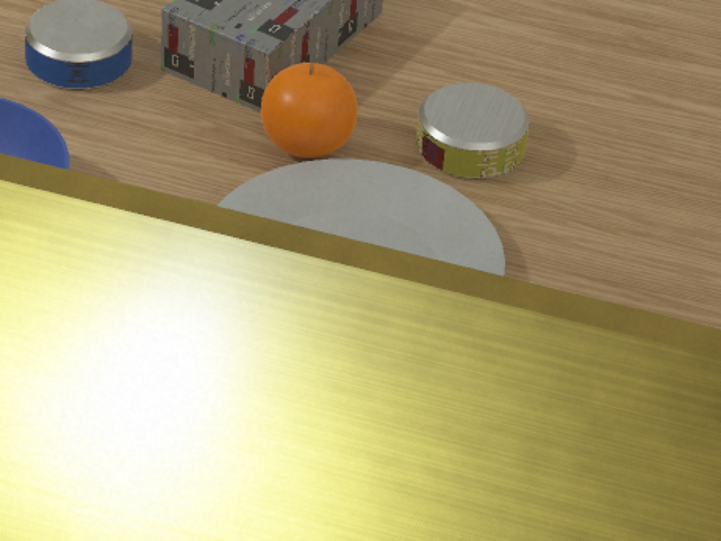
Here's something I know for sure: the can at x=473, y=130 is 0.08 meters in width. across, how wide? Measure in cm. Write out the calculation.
Physical size ~ 8.0 cm (your figure)
So the width is 8.0 cm.
